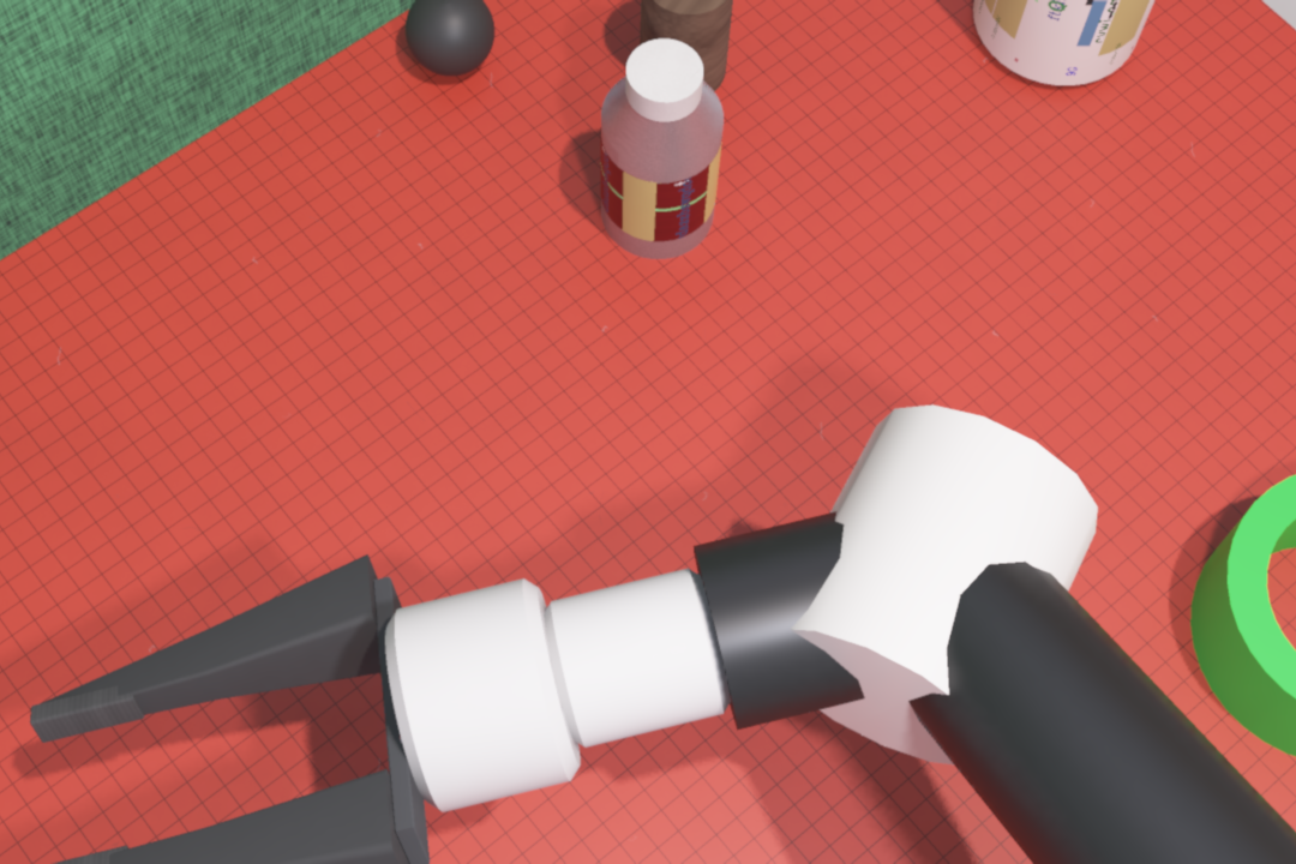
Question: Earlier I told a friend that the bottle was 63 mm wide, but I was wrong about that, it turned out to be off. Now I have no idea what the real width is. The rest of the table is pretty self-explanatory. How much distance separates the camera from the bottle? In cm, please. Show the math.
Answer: True size ≈ 4.8 cm
Endpoints: (601, 148), (720, 148)
Size in pixels = 720 - 601 = 119 px
Focal length ≈ 1840 px
Depth = focal length · true size / size in pixels = 1840 · 4.8 / 119 = 74.2 cm
